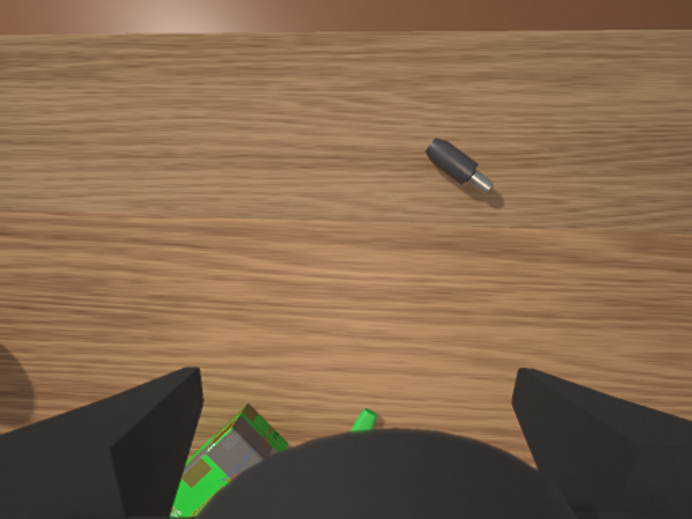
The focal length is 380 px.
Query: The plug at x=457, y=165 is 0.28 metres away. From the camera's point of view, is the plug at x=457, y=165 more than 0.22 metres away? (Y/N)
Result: Y
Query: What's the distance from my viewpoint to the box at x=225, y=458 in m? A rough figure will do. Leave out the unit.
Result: 0.28
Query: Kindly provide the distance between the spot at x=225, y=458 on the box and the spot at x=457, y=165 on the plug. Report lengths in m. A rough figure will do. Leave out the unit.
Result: 0.27
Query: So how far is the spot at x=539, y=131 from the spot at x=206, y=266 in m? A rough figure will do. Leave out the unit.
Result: 0.28
